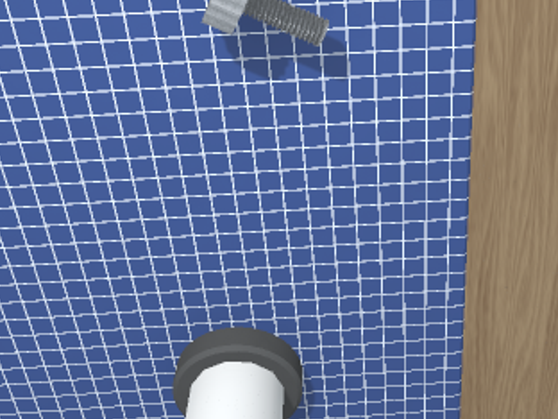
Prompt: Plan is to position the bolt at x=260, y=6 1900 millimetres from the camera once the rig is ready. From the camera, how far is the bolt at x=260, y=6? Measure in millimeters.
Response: 383 millimetres

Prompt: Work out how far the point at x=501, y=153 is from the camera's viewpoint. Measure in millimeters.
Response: 1474 millimetres

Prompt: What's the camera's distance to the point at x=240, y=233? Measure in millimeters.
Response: 495 millimetres

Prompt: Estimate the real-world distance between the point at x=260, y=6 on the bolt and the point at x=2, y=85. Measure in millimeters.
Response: 158 millimetres

